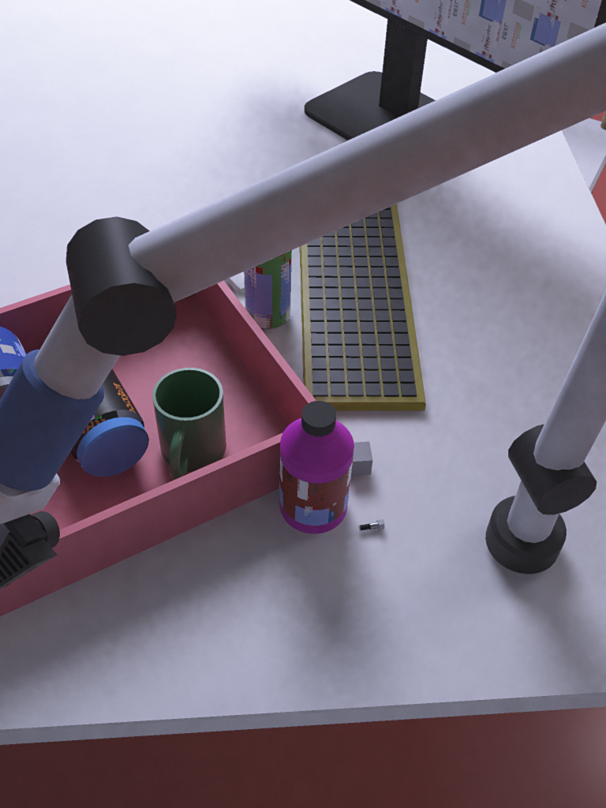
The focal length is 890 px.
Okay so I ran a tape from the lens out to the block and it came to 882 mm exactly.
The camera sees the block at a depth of 882 mm.
